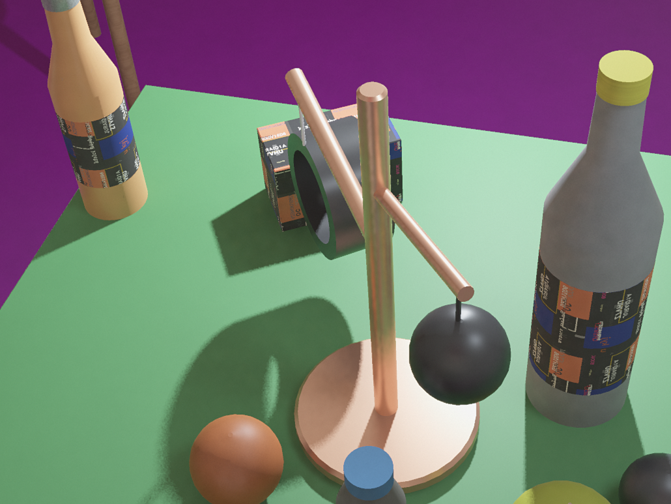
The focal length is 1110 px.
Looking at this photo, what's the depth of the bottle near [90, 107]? approximately 922 mm
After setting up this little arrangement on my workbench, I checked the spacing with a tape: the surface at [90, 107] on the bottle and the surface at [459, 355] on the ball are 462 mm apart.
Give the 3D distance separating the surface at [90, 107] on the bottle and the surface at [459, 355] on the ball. 462 mm
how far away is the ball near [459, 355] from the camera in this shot approximately 590 mm
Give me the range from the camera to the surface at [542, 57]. approximately 2206 mm
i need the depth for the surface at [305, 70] approximately 2225 mm
